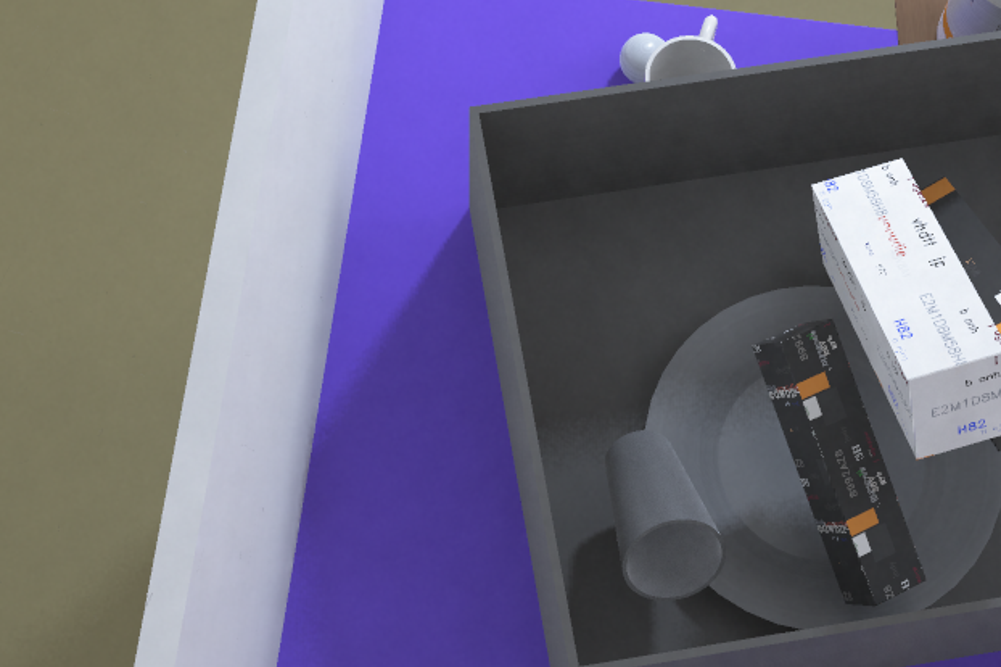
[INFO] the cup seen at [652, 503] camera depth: 4.5 feet
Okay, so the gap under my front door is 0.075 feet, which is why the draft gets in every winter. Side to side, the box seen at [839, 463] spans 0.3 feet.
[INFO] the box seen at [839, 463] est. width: 0.3 feet
